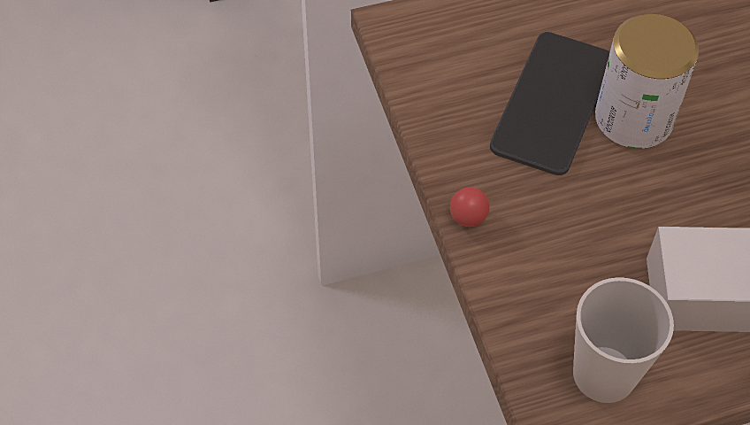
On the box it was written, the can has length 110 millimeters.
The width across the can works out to 63 millimeters.
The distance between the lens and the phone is 1019 millimeters.
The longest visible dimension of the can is 110 millimeters.
